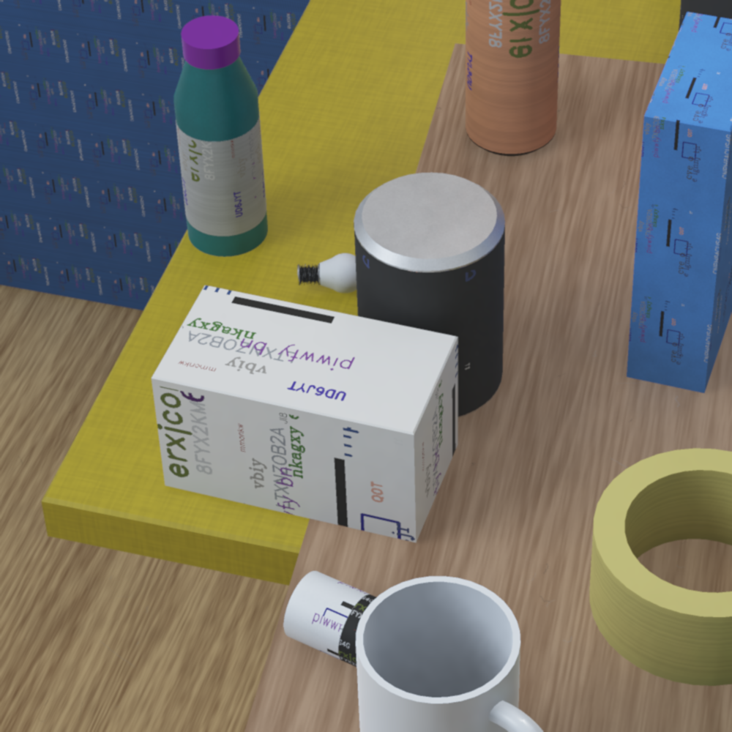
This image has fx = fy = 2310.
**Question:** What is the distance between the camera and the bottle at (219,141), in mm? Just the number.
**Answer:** 1226

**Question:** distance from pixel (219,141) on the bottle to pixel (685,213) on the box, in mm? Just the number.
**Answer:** 261

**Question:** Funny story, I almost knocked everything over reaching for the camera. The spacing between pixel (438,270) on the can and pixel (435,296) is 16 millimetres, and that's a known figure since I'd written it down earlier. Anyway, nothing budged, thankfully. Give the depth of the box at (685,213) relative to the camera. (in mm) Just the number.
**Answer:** 1095

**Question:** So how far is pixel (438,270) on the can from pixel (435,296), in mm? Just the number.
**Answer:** 16

